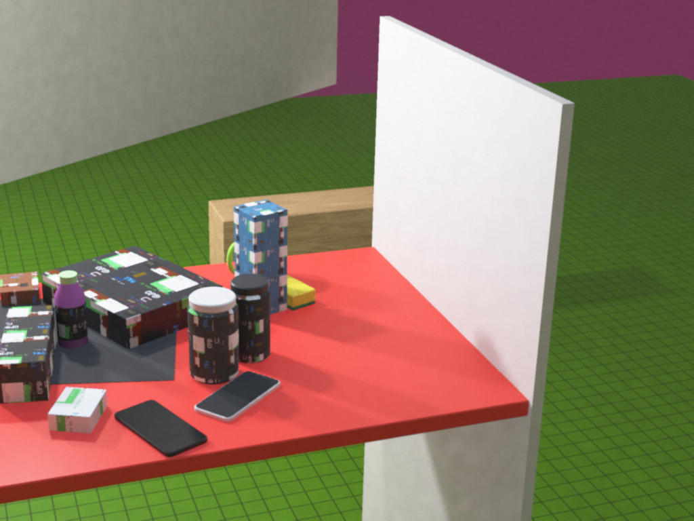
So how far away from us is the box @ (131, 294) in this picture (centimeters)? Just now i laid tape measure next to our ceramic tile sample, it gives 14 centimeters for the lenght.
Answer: about 199 centimeters
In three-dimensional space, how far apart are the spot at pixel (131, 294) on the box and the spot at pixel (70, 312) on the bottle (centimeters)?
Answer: about 13 centimeters
